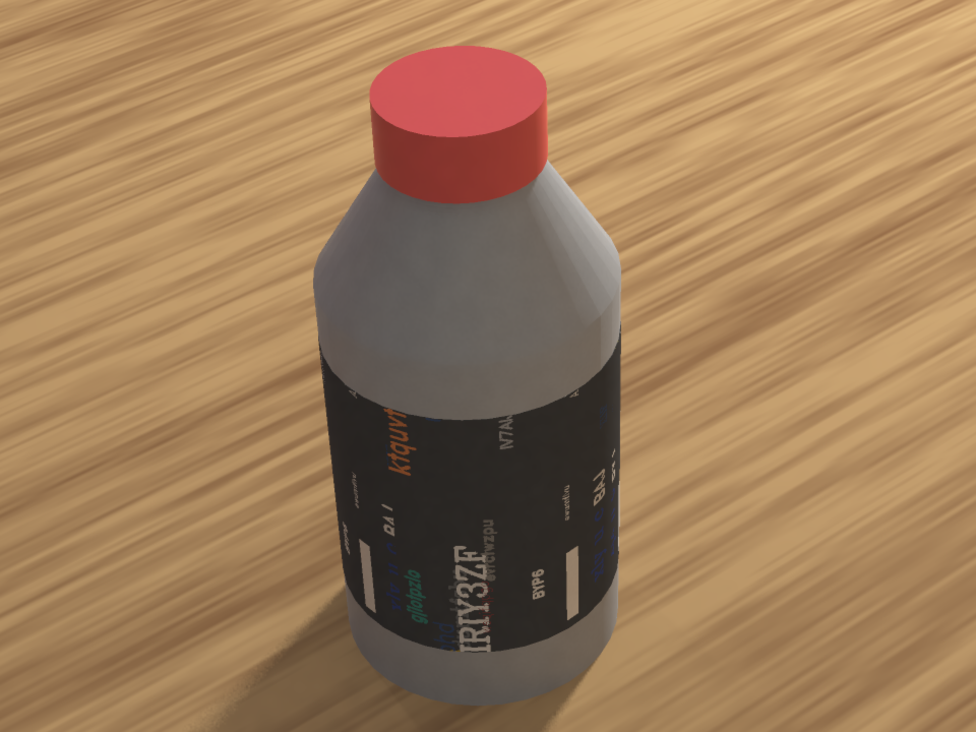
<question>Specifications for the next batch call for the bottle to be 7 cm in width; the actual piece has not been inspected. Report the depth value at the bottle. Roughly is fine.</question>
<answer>It's 35 cm away.</answer>
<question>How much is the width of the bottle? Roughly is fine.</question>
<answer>Roughly 5 cm.</answer>
